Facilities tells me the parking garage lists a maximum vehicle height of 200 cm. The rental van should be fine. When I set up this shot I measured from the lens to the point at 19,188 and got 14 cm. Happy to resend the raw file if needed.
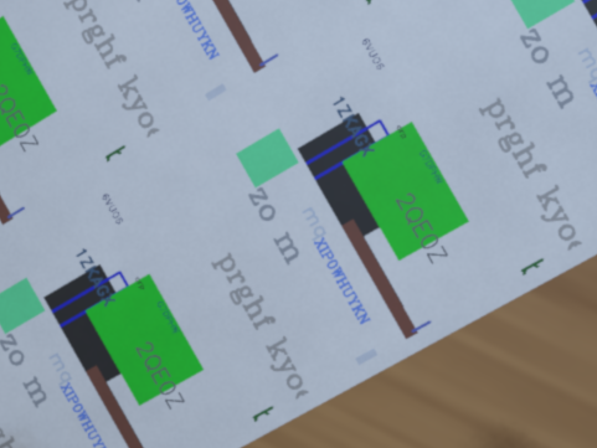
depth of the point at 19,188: 14 cm
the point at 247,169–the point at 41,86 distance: 4 cm
